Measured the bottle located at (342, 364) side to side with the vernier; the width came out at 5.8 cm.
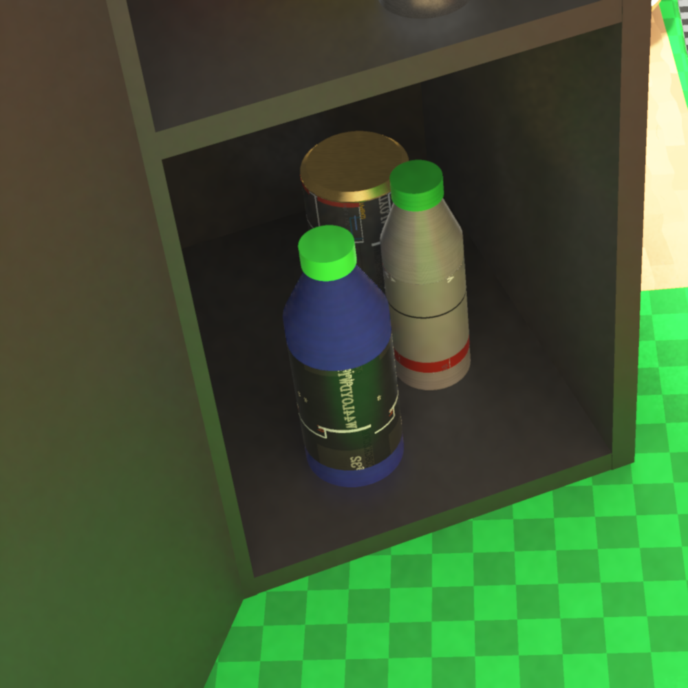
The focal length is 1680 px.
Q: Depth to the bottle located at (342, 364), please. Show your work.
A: True span = 5.8 cm (given)
Edges: (290, 364), (393, 347)
Span in pixels = √((393 - 290)² + (364 - 347)²) = 104 px
Distance = focal length × true span / span in pixels = 1680 × 5.8 / 104 = 93.7 cm
